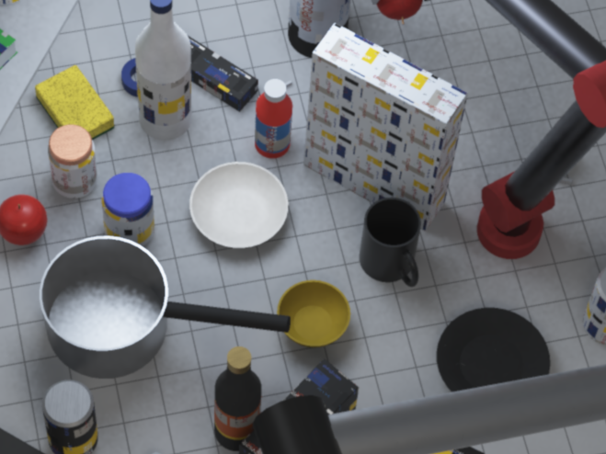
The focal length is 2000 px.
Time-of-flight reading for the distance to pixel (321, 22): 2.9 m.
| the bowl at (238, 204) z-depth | 2.9 m |
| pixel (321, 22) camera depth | 2.9 m |
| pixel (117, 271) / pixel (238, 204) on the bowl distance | 0.2 m |
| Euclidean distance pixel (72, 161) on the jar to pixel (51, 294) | 0.2 m |
